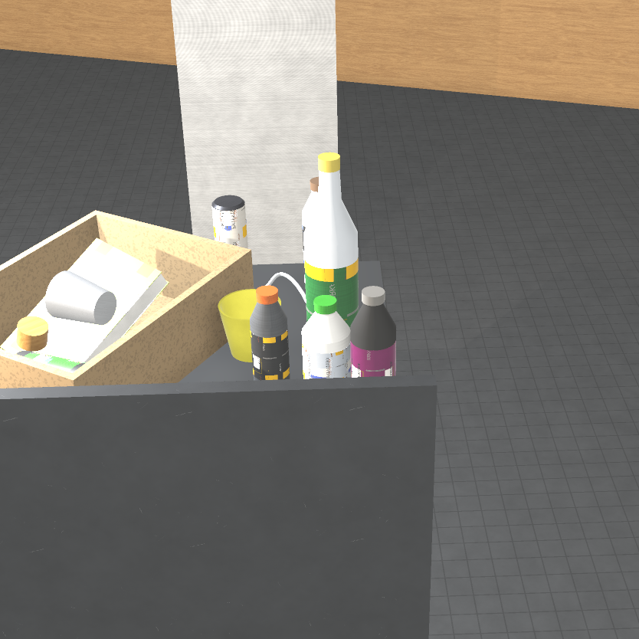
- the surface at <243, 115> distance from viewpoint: 3.1 m
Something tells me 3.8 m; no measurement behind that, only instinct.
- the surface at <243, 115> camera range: 3.1 m
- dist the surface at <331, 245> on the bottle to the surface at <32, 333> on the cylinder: 0.4 m
